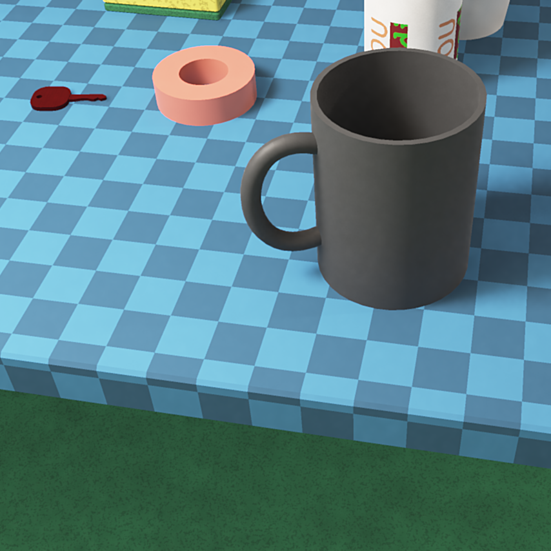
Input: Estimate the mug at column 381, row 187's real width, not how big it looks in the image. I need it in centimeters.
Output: 10.5
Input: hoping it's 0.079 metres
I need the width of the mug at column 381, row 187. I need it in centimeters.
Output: 10.5
